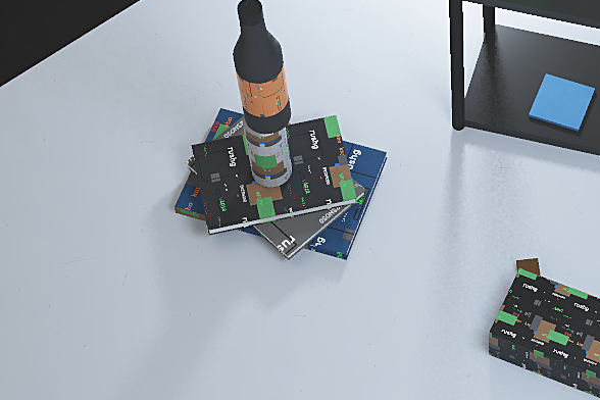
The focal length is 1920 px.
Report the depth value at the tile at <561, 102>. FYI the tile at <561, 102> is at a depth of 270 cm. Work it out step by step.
Depth ≈ 270.0 cm, as given
So the depth is 270.0 cm.
